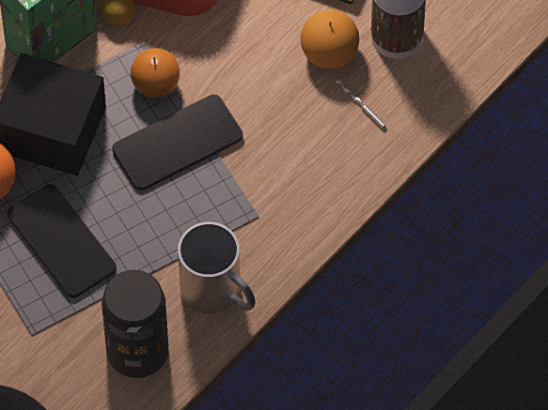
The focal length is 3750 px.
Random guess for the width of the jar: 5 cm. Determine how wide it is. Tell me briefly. Maybe 7 cm.
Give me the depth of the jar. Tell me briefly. Roughly 426 cm from the viewpoint.
